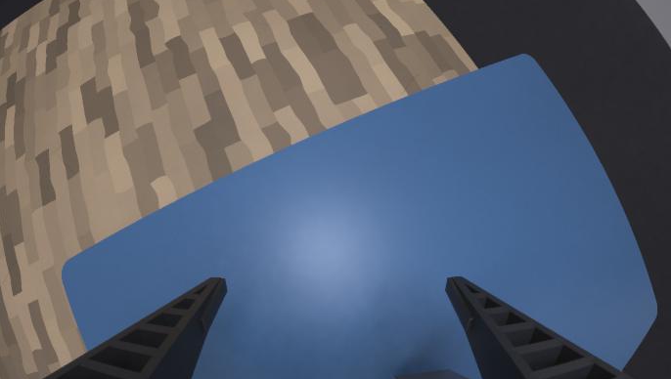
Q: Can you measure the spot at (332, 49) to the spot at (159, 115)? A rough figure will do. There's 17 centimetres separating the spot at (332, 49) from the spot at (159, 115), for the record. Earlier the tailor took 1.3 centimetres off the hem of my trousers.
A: 17 centimetres.
